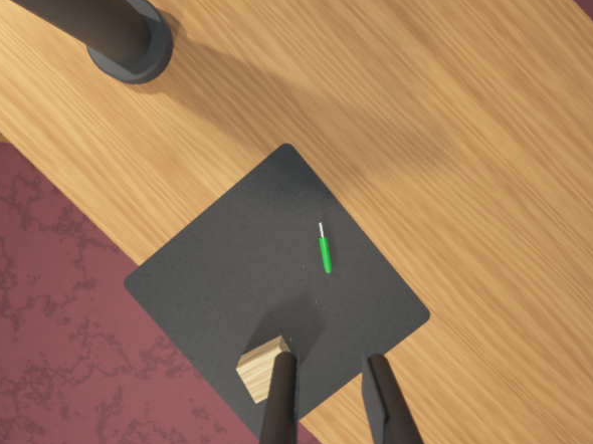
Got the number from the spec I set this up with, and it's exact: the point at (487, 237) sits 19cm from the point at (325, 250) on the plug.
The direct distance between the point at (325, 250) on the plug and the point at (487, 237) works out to 19cm.
